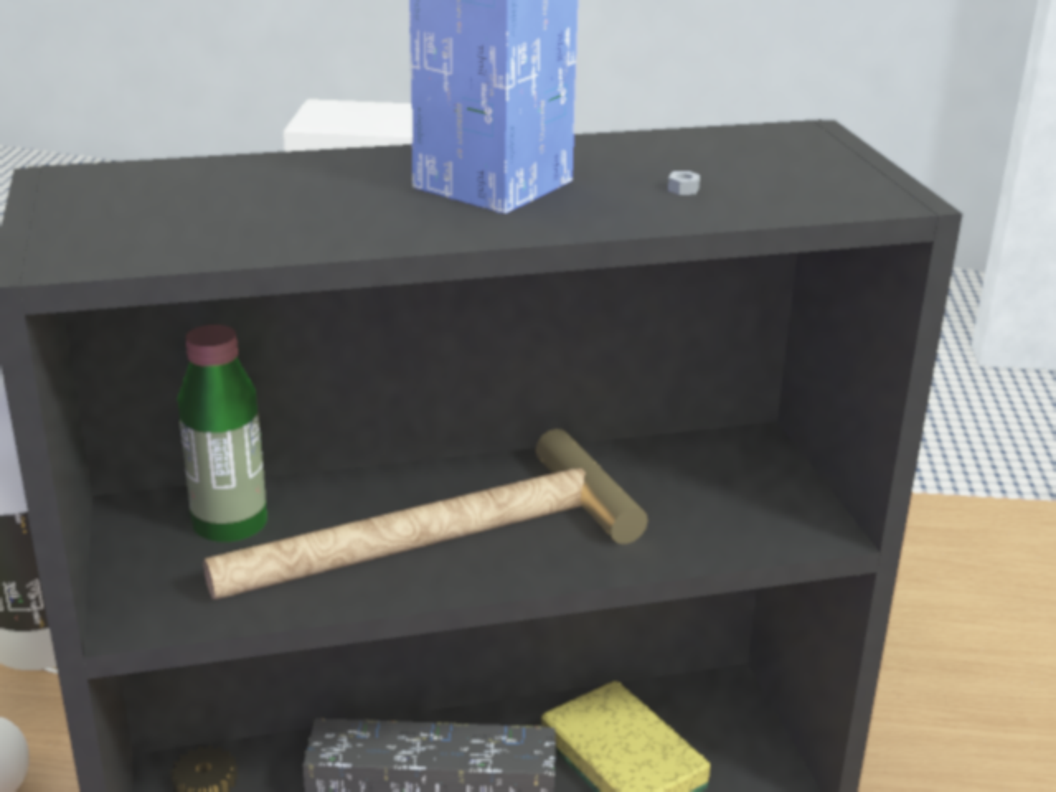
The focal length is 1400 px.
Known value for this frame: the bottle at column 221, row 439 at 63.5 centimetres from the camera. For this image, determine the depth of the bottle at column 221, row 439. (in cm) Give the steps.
Distance = 63.5 cm, as given
No estimate is needed, so the answer is 63.5 cm.
